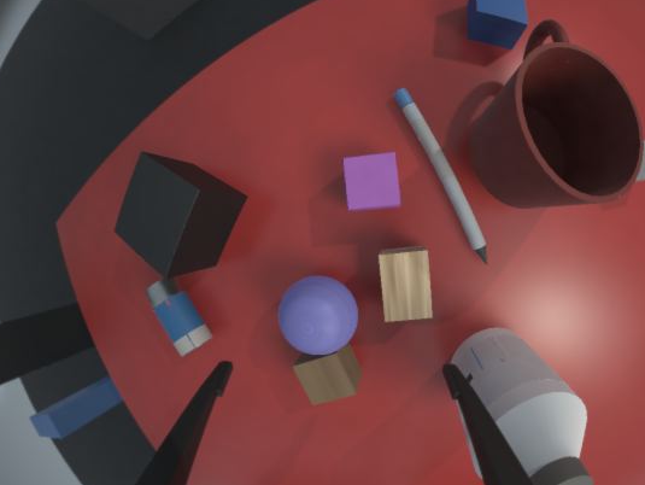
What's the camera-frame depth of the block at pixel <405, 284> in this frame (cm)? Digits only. 16.8
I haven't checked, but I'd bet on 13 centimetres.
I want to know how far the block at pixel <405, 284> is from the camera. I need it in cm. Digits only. 16.8
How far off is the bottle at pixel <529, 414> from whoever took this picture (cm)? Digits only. 9.4
